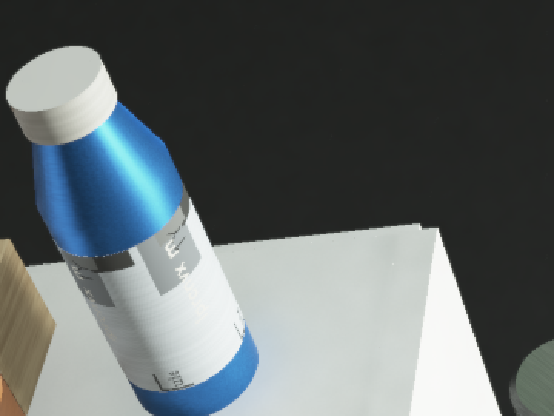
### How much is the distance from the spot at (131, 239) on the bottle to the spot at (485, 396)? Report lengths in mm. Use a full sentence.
The spot at (131, 239) on the bottle and the spot at (485, 396) are 183 millimeters apart.

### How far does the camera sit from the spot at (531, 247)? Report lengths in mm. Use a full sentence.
Along the camera's viewing axis, the spot at (531, 247) is 2180 millimeters out.

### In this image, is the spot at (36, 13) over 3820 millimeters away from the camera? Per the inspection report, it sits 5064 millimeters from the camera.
yes

